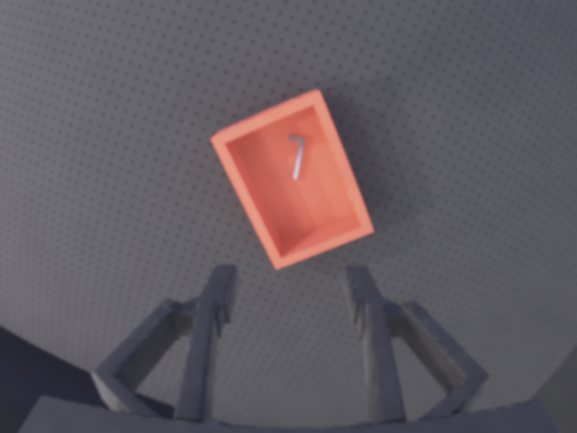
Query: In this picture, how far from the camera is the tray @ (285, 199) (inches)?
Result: 12.2 inches.
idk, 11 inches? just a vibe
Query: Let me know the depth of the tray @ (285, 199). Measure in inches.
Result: 12.2 inches.
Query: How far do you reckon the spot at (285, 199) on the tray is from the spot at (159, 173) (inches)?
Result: 4.4 inches.
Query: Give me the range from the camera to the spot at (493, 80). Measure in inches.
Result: 10.8 inches.
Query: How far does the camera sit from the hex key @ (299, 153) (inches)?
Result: 11.5 inches.
